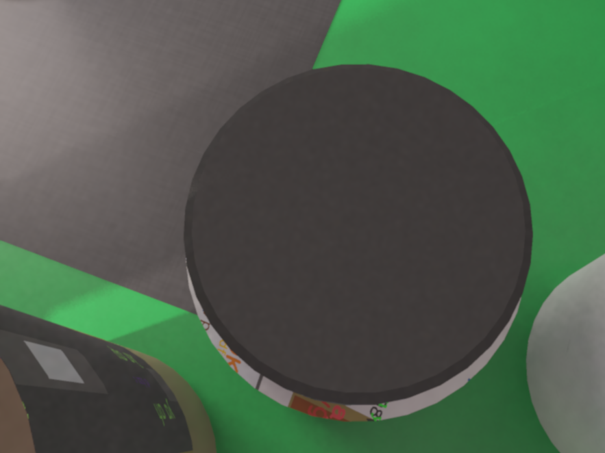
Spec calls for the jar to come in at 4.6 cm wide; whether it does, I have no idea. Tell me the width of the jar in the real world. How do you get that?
Depth: about 14.9 cm
Edges: (184, 242), (532, 242)
Size in the image = 532 - 184 = 348 px
Focal length: about 750 px
Real size = depth * size in the image / focal length = 14.9 * 348 / 750 = 6.9 cm
